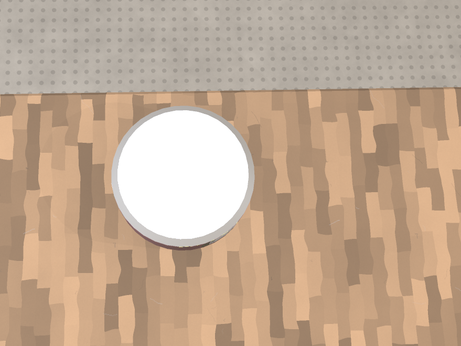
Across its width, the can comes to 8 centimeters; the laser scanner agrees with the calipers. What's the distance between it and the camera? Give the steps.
Real size = 8.0 cm, as given
Opposite edges: (123, 215), (243, 139)
Apparent size = √((243 - 123)² + (215 - 139)²) = 142 px
Focal length ≈ 710 px
Distance from the camera = focal length · real size / apparent size = 710 · 8.0 / 142 = 40.0 cm
